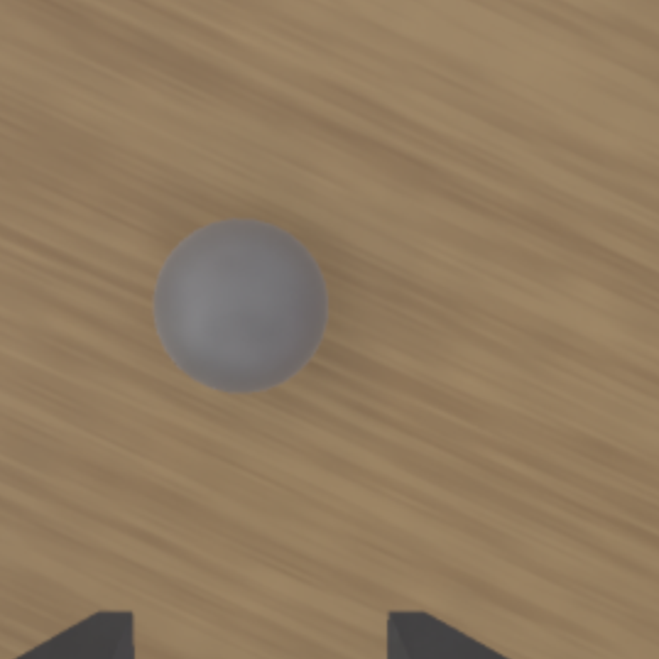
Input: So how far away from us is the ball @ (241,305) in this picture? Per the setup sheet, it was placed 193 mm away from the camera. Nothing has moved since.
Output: 193 mm
